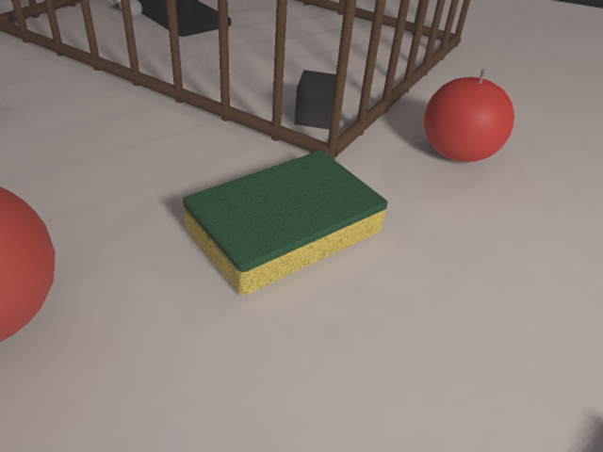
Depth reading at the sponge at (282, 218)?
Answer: Around 0.298 metres
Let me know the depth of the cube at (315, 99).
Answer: Around 0.412 metres
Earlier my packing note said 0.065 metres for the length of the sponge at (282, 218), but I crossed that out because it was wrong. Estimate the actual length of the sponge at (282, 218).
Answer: Around 0.108 metres
